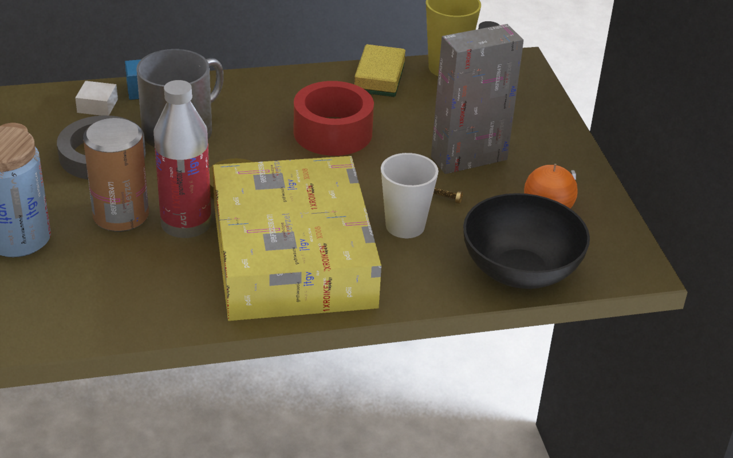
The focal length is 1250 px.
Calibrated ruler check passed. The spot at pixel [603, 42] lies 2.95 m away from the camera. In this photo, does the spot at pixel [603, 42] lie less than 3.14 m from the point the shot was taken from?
Yep
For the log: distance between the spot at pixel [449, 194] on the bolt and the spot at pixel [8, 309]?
0.45 m
